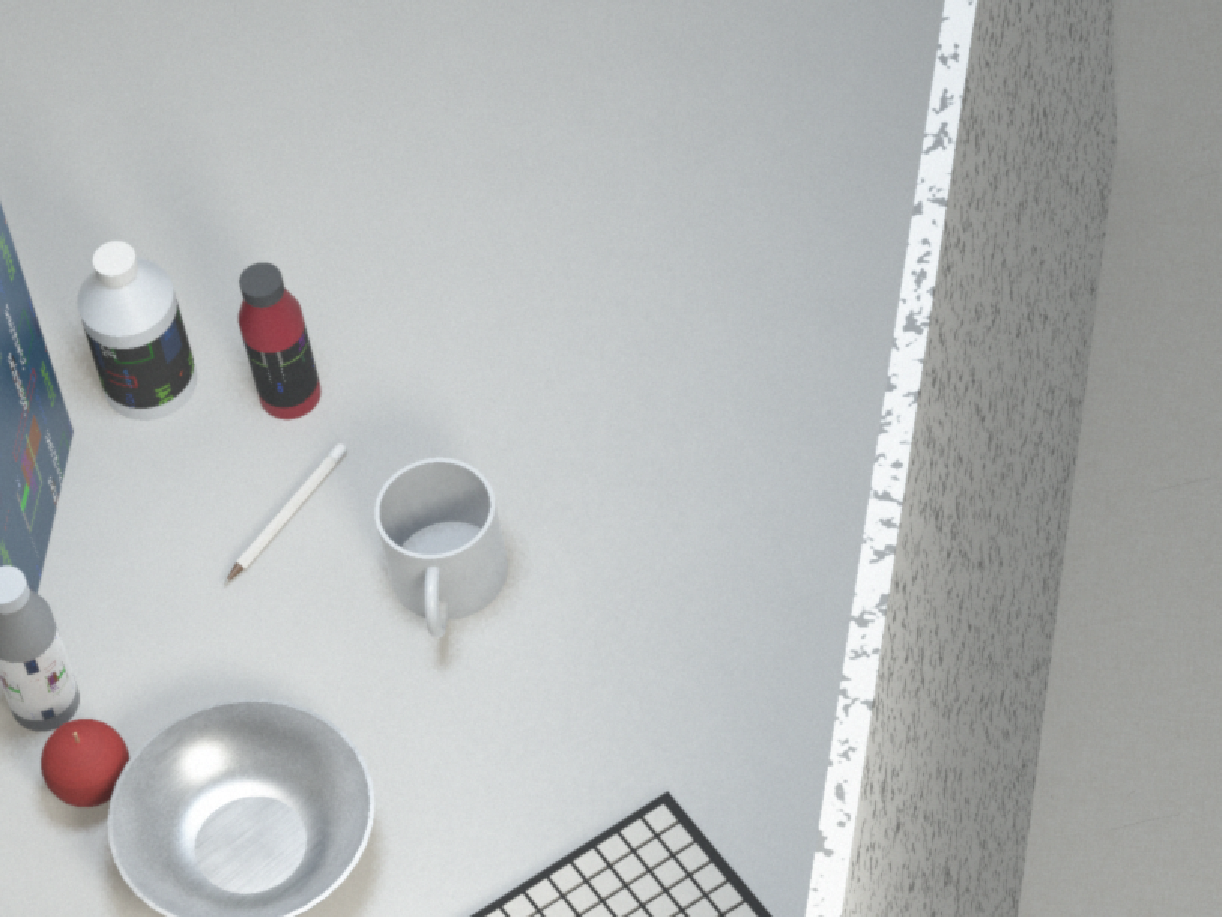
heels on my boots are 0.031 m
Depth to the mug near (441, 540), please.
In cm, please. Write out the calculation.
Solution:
Real size: about 8.1 cm
Edges: (385, 560), (500, 532)
Size in the image = sqrt((500 - 385)^2 + (560 - 532)^2) = 118 px
Focal length: about 5300 px
Distance from the camera = focal length * real size / size in the image = 5300 * 8.1 / 118 = 363.8 cm
